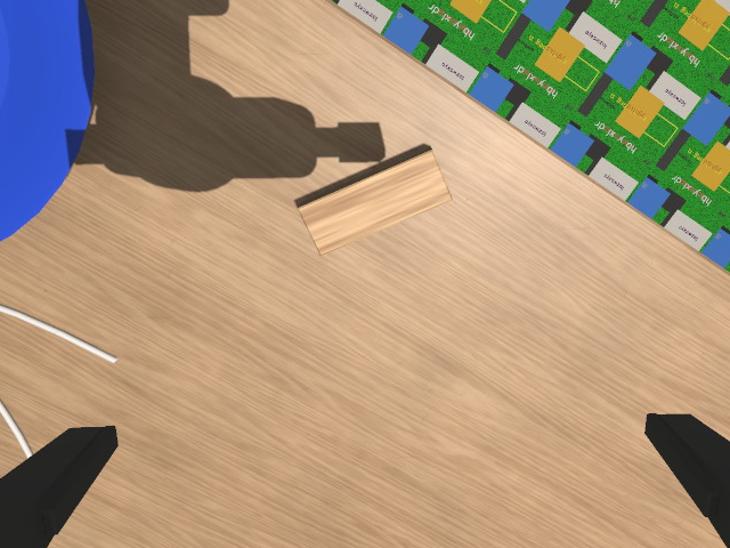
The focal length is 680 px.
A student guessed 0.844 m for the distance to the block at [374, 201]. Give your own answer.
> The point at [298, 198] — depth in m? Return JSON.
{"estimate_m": 0.436}
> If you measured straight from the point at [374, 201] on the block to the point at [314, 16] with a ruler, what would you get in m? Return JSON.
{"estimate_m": 0.114}
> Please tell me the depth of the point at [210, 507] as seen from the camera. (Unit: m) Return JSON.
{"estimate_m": 0.504}
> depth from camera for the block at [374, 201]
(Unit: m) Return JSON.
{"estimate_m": 0.412}
